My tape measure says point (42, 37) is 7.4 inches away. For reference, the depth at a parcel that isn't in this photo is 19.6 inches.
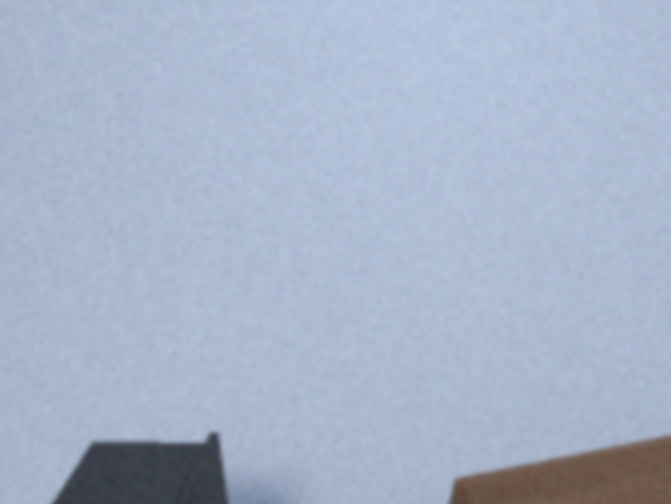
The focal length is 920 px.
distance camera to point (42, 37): 7.4 inches
